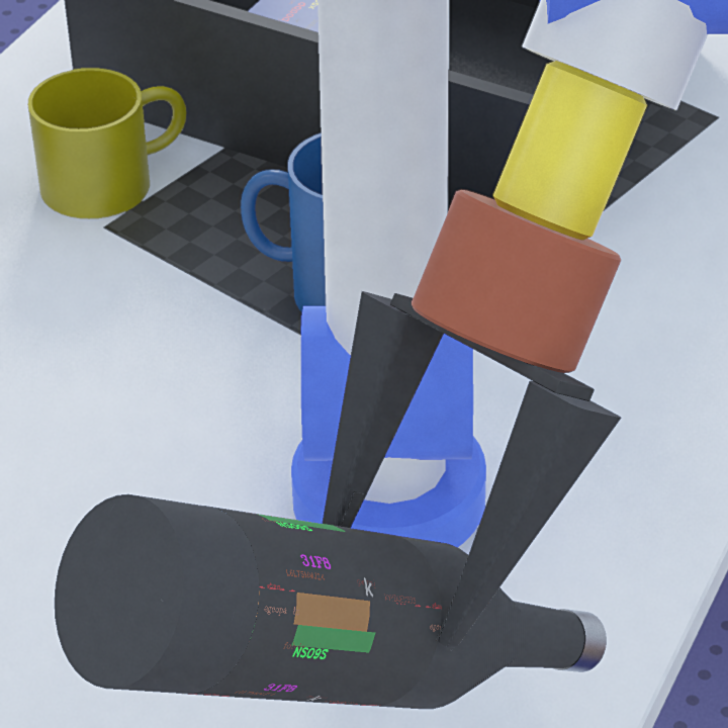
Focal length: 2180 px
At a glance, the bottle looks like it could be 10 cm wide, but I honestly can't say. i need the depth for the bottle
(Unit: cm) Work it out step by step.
Actual size ≈ 7.5 cm
Edges: (324, 703), (336, 526)
Size in the image = √((336 - 324)² + (703 - 526)²) = 177 px
Distance = focal length × actual size / size in the image = 2180 × 7.5 / 177 = 92.4 cm
